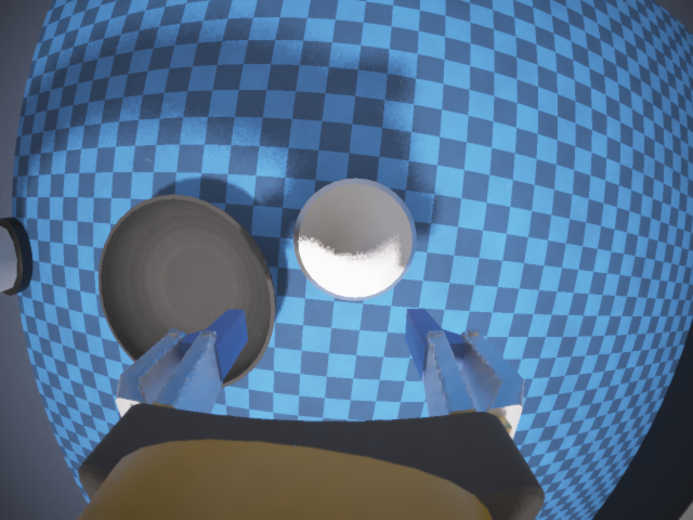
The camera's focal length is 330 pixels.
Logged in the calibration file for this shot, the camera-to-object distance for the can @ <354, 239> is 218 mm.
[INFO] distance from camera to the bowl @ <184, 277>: 250 mm
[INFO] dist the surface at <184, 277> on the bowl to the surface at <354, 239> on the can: 147 mm
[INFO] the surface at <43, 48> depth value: 201 mm
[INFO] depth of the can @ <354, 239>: 218 mm
